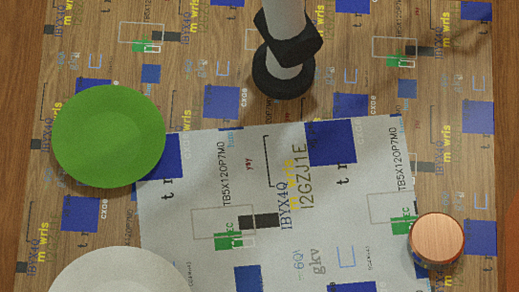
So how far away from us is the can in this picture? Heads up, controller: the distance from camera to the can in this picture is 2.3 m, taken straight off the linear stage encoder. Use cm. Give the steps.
Depth ≈ 230.0 cm (your figure)
No estimate is needed, so the answer is 230.0 cm.
